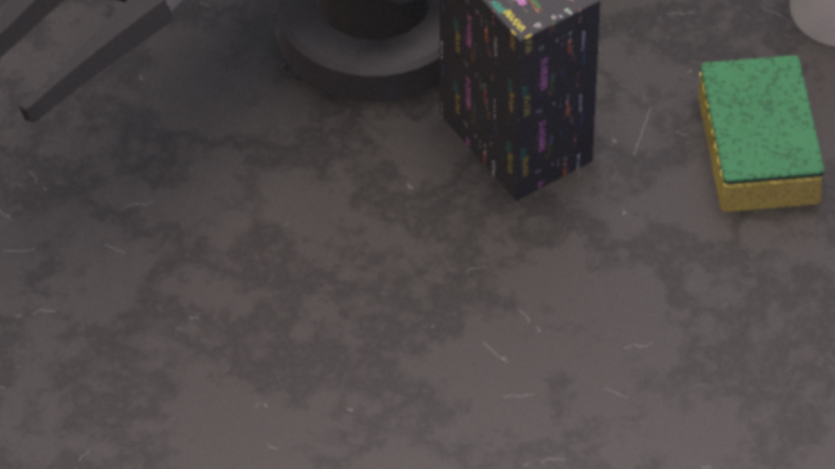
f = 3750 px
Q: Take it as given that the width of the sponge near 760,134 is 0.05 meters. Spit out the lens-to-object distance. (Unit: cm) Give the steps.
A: True size ≈ 5.0 cm (given)
Endpoints: (709, 144), (813, 123)
Size in the image = √((813 − 709)² + (144 − 123)²) = 106 px
Distance from the camera = focal length × true size ÷ size in the image = 3750 × 5.0 ÷ 106 = 176.9 cm
